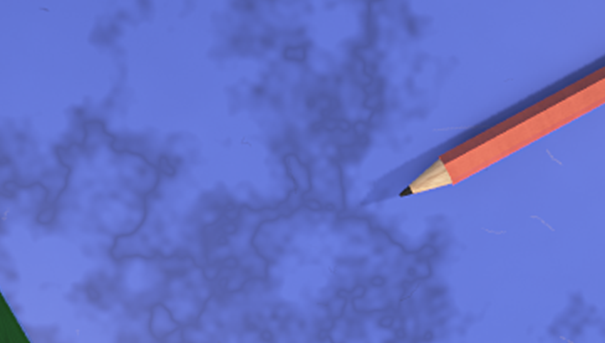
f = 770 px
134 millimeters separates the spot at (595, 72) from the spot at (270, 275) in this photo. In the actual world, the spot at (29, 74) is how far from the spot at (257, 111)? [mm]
approximately 75 millimeters
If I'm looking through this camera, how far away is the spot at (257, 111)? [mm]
approximately 271 millimeters
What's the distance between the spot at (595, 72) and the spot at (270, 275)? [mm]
134 millimeters
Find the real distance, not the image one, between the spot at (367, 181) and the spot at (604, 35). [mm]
approximately 97 millimeters
